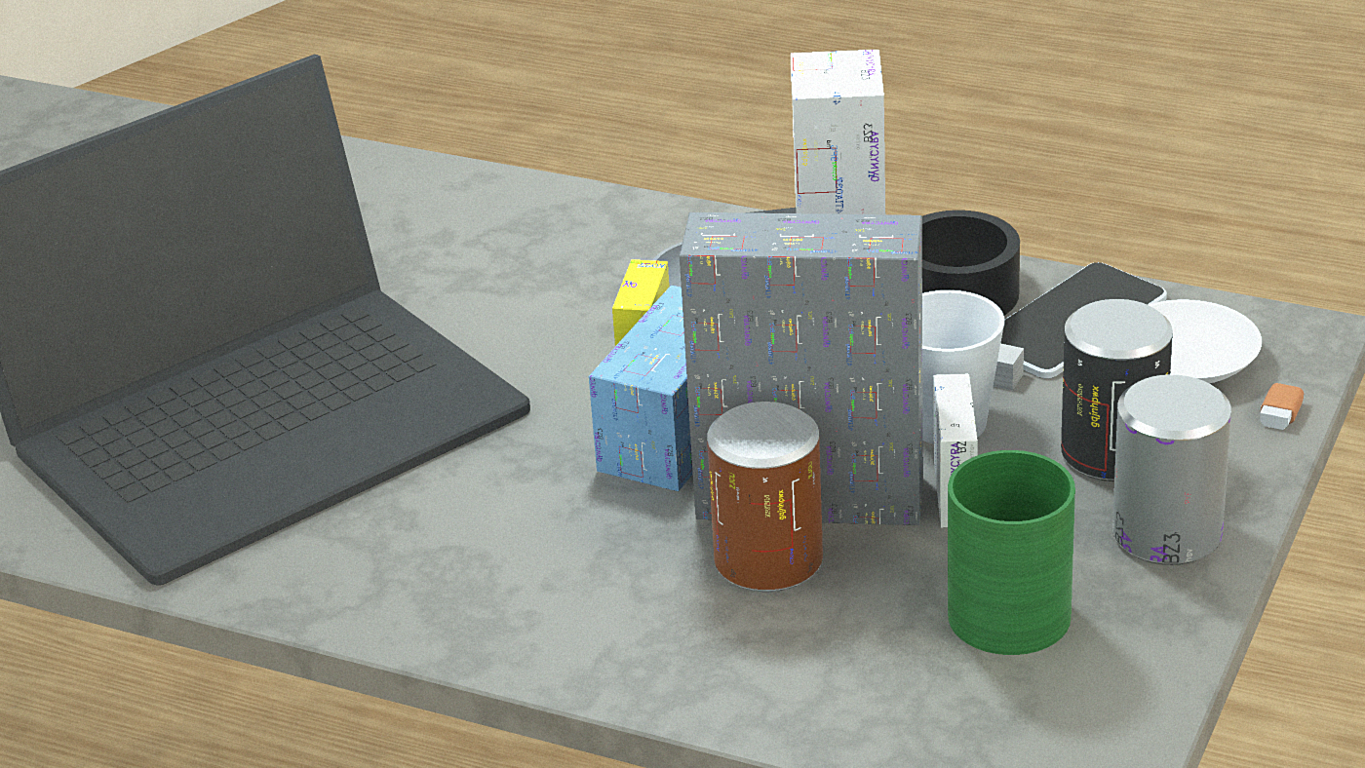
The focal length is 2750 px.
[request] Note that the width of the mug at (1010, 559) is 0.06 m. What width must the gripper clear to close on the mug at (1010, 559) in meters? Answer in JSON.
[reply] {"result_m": 0.06}
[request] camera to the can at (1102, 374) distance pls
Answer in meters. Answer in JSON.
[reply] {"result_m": 1.43}
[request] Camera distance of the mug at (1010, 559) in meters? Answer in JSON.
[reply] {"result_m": 1.32}
